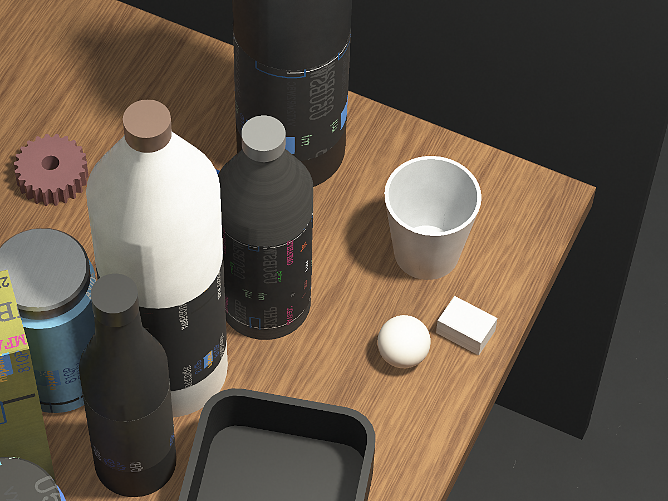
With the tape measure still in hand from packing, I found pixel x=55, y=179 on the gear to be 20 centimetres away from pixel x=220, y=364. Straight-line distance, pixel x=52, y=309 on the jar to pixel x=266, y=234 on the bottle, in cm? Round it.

14 centimetres

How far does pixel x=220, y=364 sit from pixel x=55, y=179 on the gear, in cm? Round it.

20 centimetres

